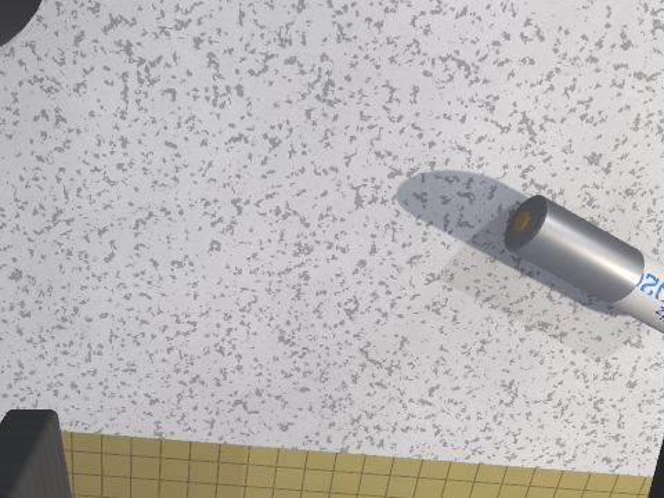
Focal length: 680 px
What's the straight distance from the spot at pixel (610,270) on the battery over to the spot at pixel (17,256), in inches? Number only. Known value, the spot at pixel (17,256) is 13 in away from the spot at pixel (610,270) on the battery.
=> 13
